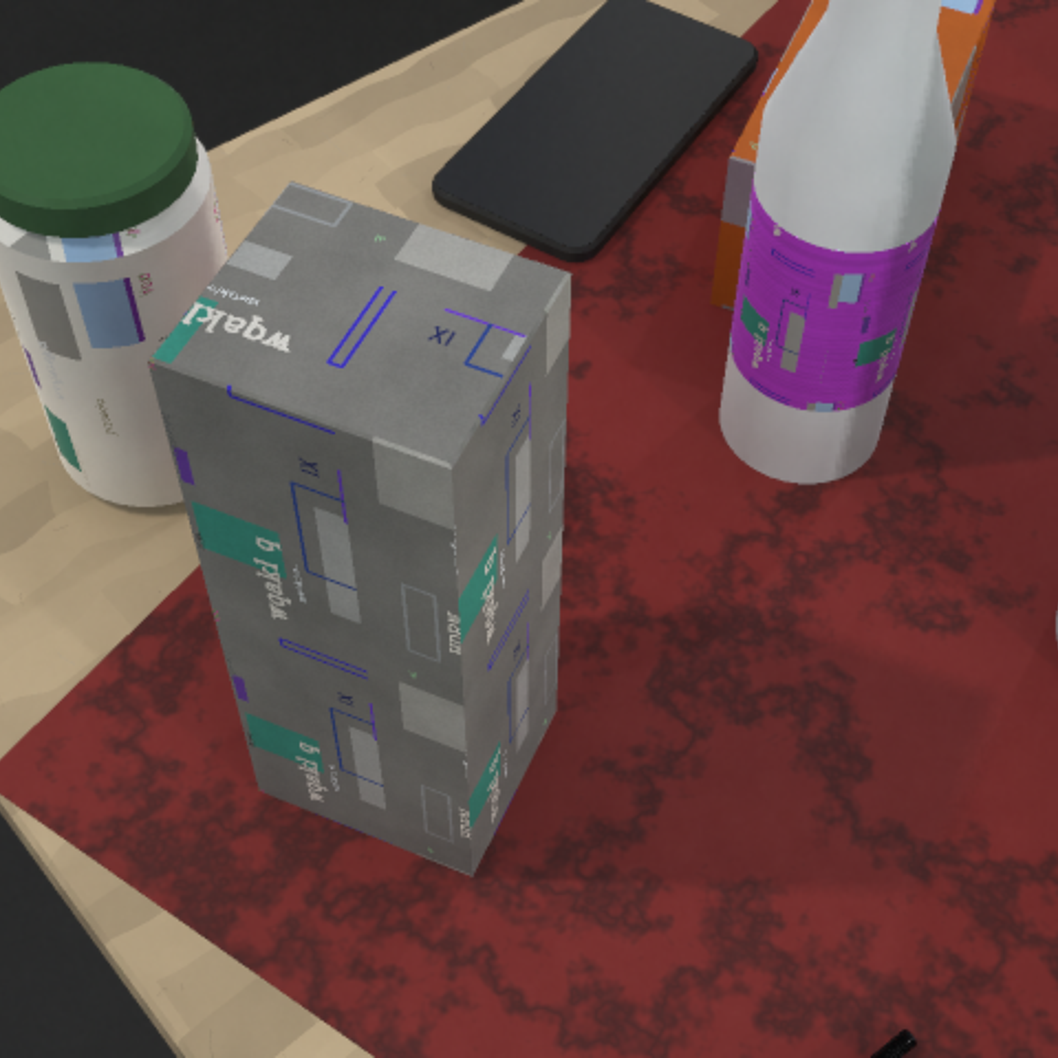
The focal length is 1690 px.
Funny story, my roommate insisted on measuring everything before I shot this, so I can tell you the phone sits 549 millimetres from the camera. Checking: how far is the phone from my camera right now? 549 millimetres
